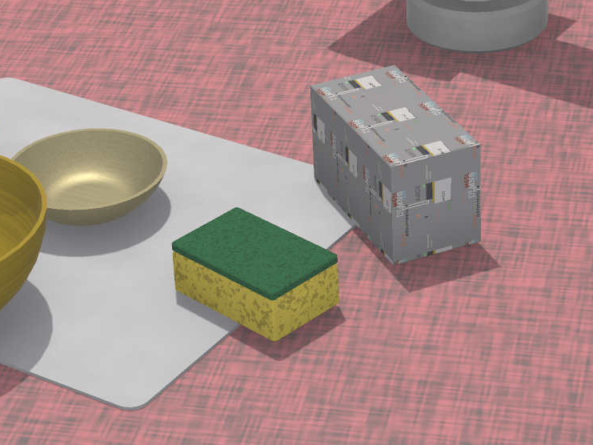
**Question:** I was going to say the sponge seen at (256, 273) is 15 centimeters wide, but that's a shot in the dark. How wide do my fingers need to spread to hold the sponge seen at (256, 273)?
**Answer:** 7 centimeters

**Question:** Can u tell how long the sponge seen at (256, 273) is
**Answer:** 10 centimeters

